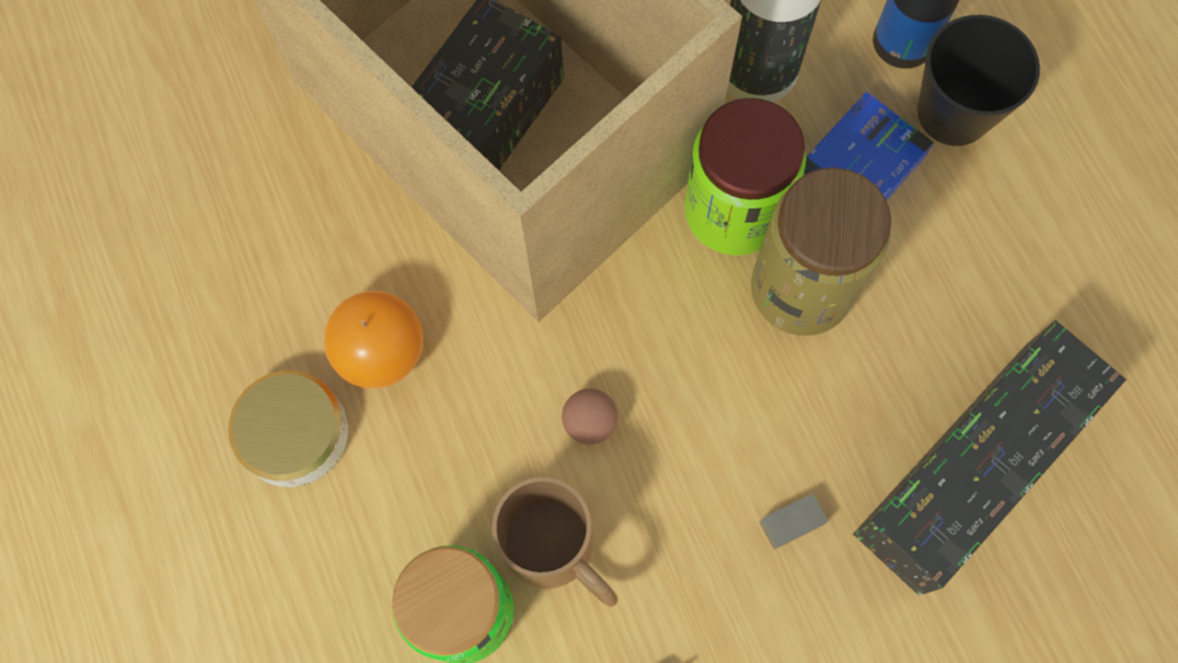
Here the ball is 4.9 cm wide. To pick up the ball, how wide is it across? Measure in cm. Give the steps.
Physical size = 4.9 cm, as given
No estimate is needed, so the answer is 4.9 cm.
